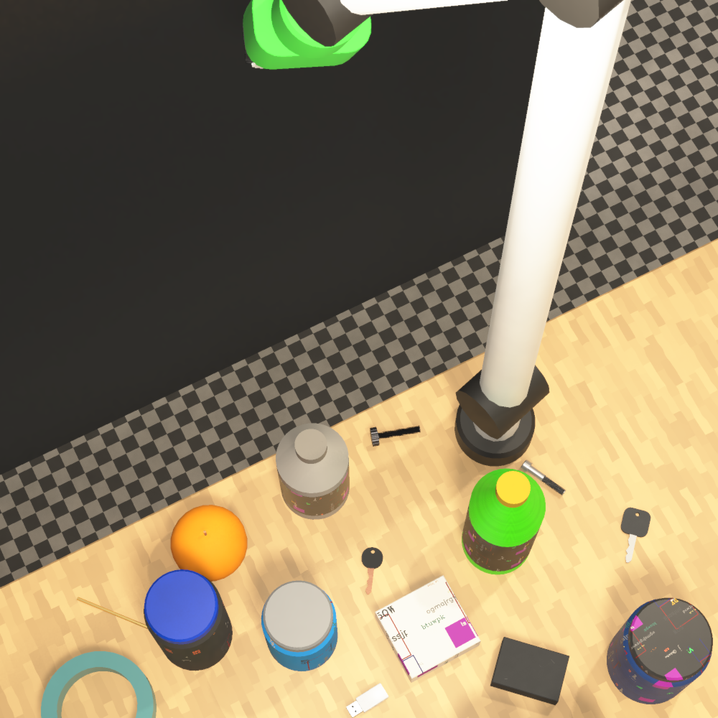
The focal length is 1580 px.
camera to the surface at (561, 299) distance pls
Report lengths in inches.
93
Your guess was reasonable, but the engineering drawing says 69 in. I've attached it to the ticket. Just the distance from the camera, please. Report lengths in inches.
69
